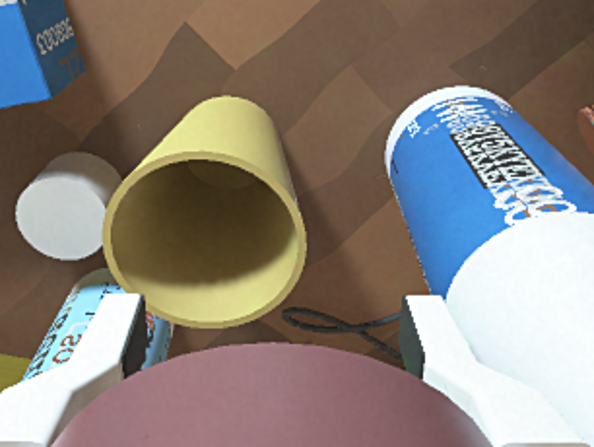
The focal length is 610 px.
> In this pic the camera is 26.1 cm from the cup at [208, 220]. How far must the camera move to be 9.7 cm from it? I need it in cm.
16.4 cm
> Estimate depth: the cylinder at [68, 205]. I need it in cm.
25.9 cm
